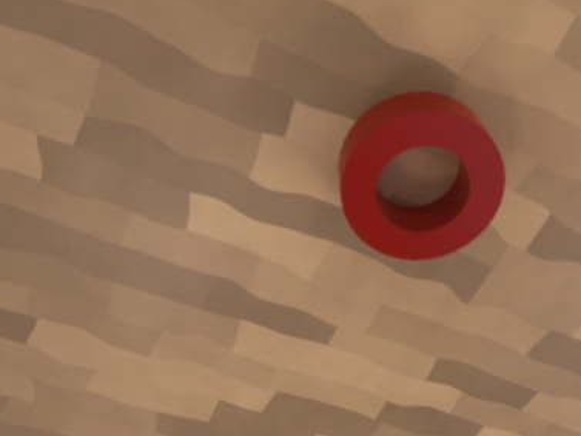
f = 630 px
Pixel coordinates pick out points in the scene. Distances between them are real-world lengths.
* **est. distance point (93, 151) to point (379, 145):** 9.9 cm
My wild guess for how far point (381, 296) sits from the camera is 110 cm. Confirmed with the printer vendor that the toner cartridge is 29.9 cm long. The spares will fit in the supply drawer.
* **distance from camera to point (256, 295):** 25.5 cm
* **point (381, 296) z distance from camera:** 25.4 cm
